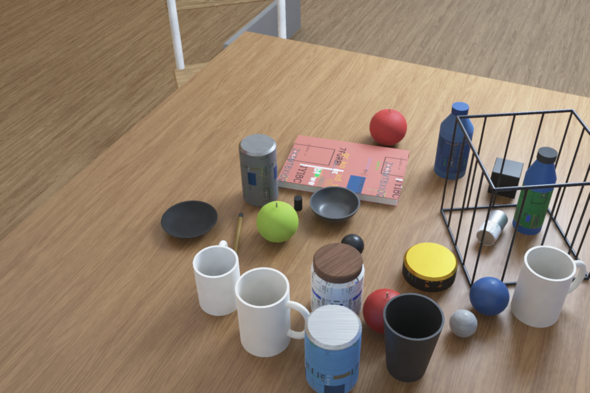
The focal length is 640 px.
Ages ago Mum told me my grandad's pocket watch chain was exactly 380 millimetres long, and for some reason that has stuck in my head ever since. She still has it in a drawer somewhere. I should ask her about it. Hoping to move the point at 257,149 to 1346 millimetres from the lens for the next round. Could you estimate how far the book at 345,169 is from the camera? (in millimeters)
1236 millimetres

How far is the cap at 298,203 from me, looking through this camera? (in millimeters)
1158 millimetres

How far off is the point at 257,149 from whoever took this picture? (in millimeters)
1110 millimetres

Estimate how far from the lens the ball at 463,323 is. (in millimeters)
922 millimetres

